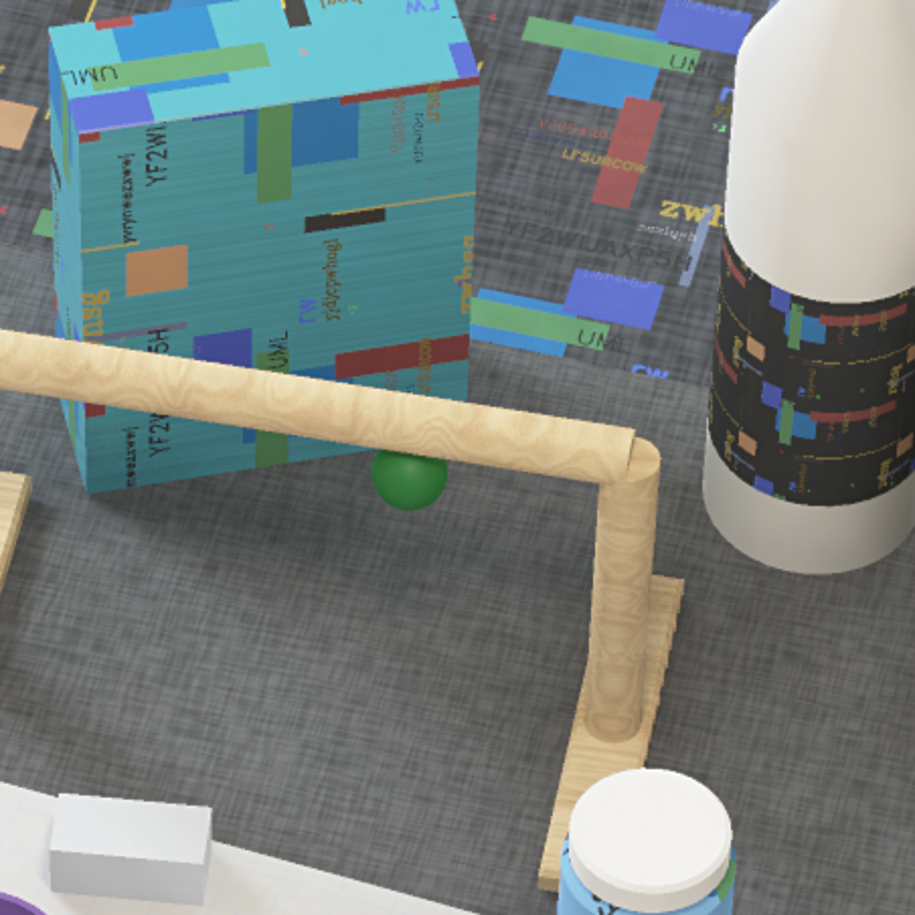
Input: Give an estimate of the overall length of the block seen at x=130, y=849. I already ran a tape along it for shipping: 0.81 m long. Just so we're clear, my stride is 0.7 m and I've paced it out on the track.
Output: Roughly 0.06 m. The 0.81 m figure must have the wrong number or unit.
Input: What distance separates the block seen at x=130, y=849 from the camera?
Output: approximately 2.65 m
